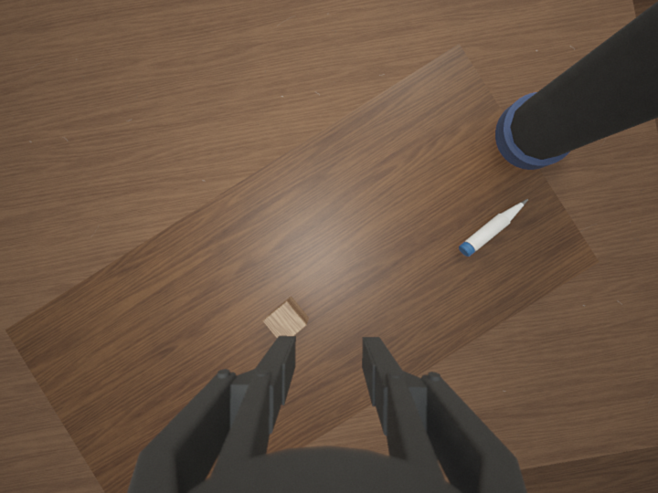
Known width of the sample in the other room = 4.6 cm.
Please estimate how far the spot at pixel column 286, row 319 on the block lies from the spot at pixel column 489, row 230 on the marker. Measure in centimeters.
26.4
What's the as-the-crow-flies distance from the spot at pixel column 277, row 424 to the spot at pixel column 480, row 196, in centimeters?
38.9
